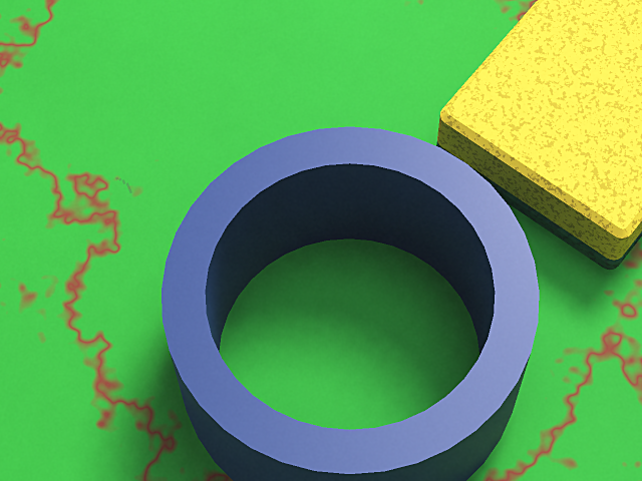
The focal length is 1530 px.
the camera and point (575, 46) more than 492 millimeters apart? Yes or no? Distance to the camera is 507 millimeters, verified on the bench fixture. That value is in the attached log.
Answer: yes
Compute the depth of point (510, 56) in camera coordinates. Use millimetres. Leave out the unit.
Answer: 506
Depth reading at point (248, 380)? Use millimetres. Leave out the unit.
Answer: 487
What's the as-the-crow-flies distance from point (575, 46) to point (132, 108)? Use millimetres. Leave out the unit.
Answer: 153
